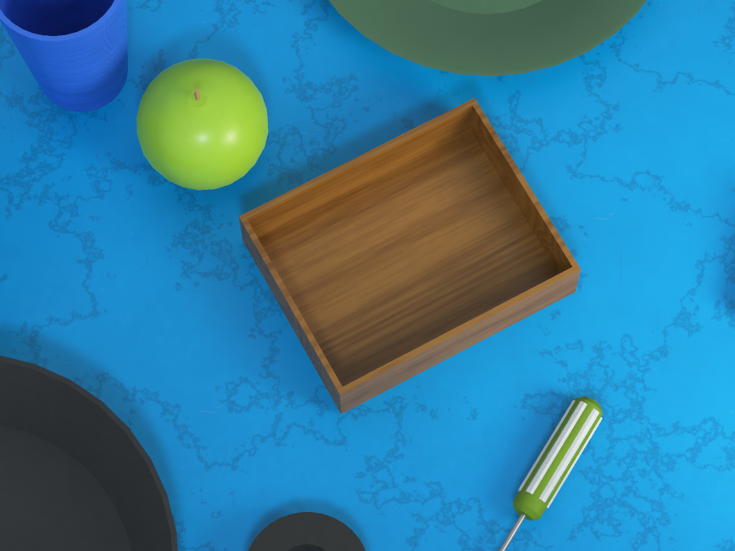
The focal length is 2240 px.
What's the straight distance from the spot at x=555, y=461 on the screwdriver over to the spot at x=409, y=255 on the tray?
14.7 centimeters
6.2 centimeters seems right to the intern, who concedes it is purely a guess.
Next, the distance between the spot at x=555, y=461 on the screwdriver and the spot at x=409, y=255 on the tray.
14.7 centimeters
